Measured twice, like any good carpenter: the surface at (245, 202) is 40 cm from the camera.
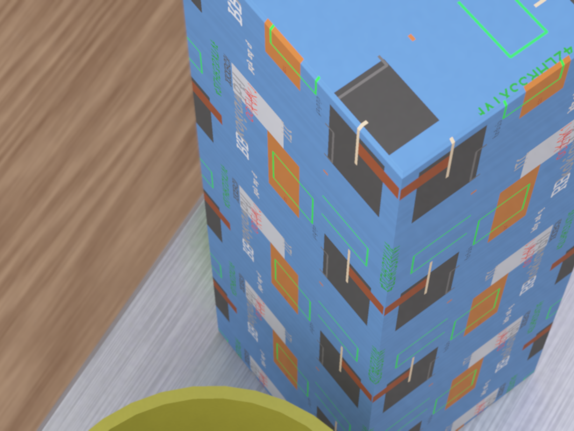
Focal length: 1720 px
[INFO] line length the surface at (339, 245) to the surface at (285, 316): 8 cm
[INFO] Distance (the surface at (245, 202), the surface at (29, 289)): 104.9 cm
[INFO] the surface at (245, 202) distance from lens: 40 cm
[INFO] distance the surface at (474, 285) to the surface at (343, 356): 3.9 cm
